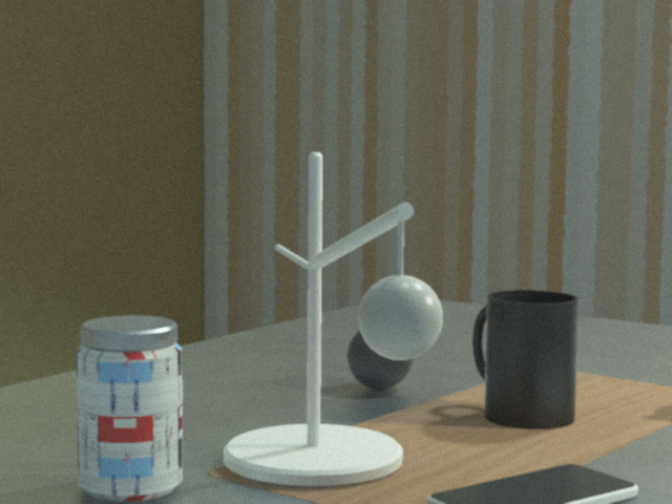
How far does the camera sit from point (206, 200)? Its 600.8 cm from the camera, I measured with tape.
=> 600.8 cm, going by the figure you gave.
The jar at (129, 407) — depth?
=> The camera is 103.6 cm from the jar at (129, 407).
